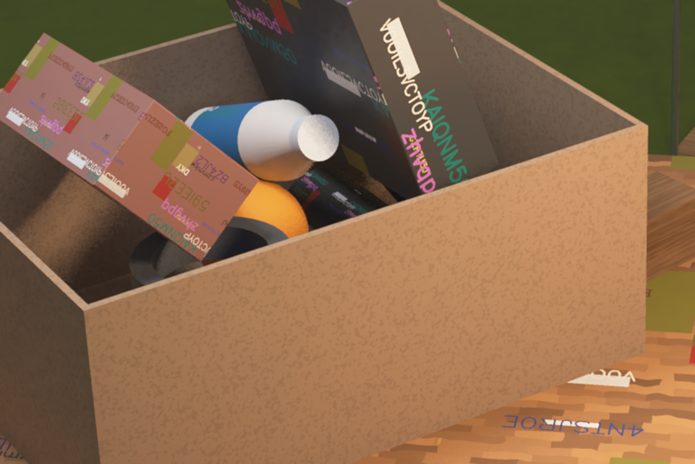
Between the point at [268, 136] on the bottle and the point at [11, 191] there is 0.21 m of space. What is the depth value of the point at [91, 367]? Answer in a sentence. The depth is 1.6 m.
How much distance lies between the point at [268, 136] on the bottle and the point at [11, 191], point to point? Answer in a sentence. I get 0.21 m.
